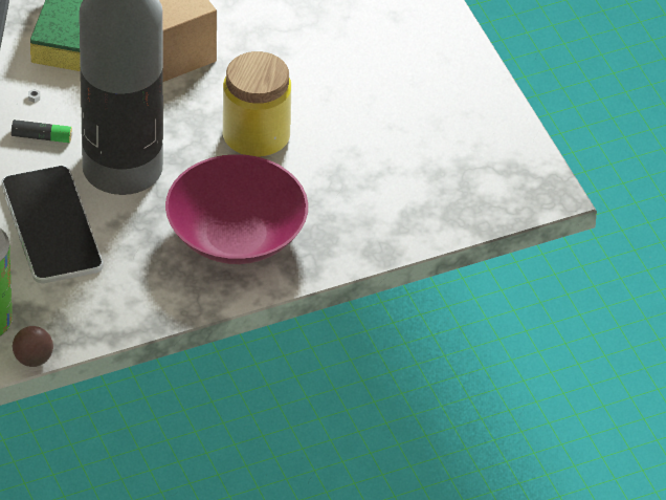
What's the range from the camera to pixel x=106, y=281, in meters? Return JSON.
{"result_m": 5.07}
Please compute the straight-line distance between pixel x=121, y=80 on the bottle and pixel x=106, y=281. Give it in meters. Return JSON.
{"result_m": 0.22}
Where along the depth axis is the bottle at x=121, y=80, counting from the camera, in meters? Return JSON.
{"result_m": 5.03}
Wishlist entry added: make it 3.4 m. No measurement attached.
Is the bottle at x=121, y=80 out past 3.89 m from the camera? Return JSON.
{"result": true}
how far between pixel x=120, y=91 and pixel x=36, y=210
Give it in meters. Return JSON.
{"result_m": 0.18}
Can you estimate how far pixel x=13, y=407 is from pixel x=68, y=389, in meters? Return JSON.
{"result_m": 0.08}
